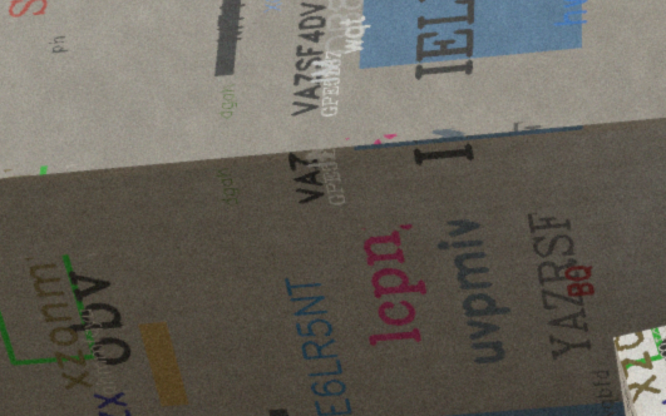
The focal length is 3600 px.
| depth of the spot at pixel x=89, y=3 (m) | 0.496 |
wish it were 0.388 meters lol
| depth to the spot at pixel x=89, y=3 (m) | 0.496 |
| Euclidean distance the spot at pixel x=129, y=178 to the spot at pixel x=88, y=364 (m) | 0.036 |
